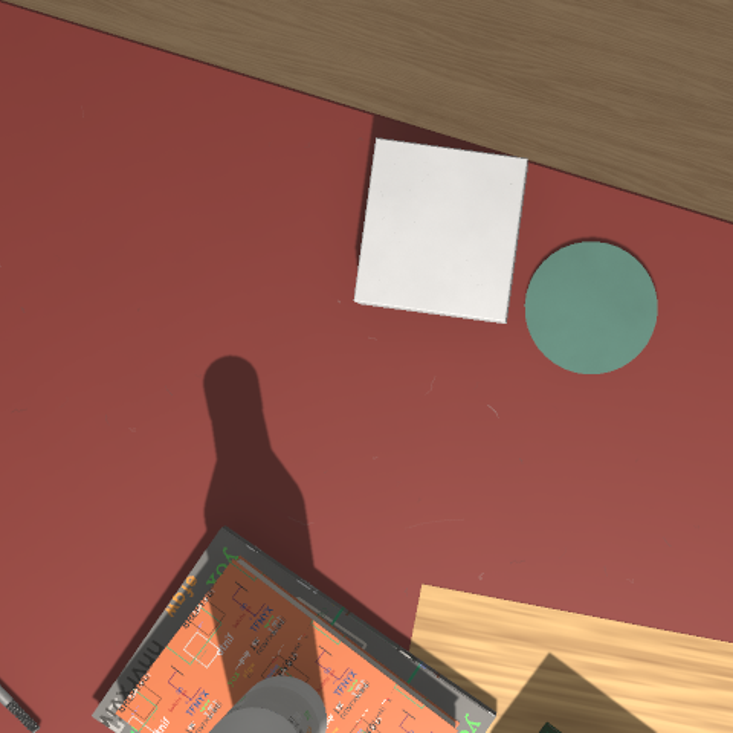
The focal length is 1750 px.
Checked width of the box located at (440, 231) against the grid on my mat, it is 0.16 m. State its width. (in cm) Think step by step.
Physical size ≈ 16.0 cm (from the question)
Answer: 16.0 cm
